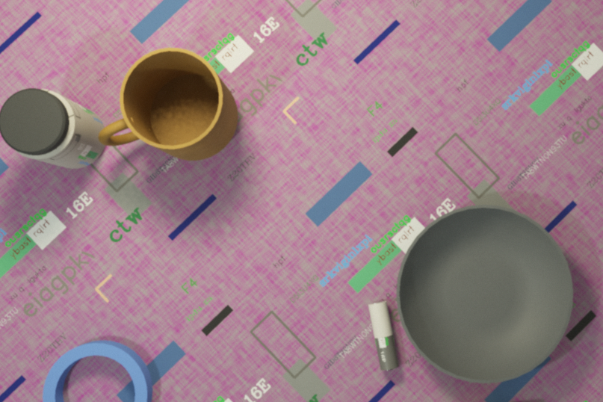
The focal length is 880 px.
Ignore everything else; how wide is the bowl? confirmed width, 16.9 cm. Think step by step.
Physical size = 16.9 cm (from the question)
Answer: 16.9 cm
